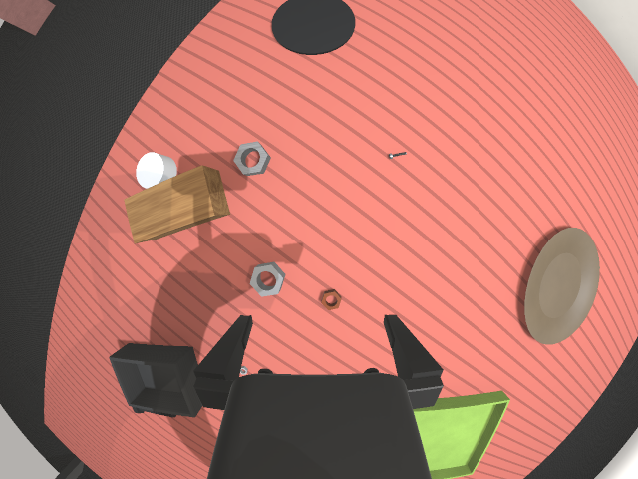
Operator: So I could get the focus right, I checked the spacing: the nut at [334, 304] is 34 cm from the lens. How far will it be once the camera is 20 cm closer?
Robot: 14 cm
